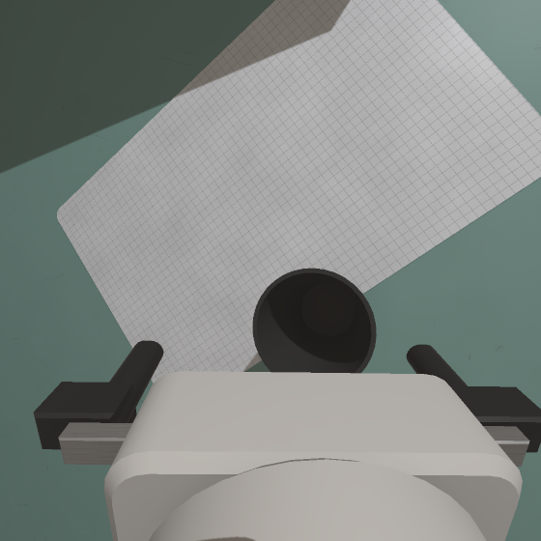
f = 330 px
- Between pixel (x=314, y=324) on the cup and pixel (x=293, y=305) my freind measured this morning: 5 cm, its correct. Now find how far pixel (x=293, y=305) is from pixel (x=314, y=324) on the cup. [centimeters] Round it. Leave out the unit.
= 5
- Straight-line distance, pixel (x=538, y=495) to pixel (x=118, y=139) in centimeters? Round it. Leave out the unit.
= 72
